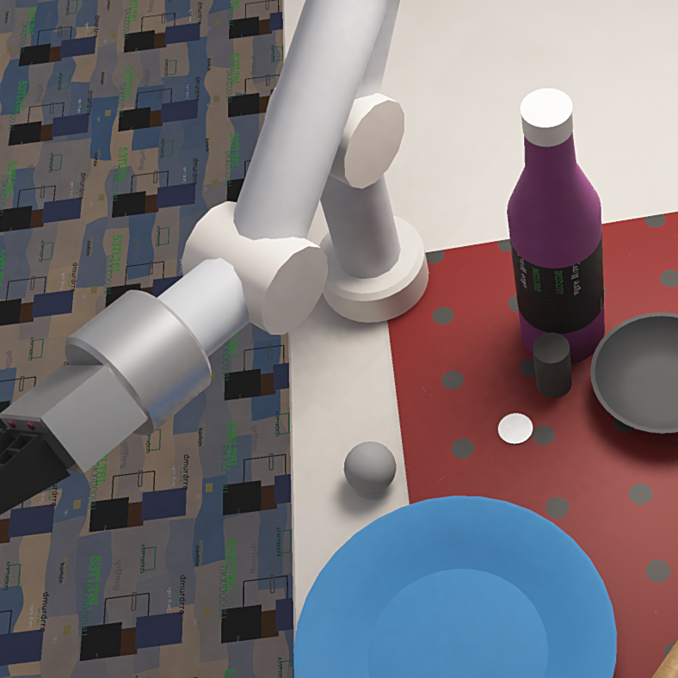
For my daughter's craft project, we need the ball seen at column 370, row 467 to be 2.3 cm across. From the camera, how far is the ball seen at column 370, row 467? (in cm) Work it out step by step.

Physical size ≈ 3.3 cm
Edges: (344, 467), (395, 467)
Size in pixels = 395 - 344 = 51 px
Focal length ≈ 1390 px
Distance = focal length · physical size / size in pixels = 1390 · 3.3 / 51 = 89.9 cm
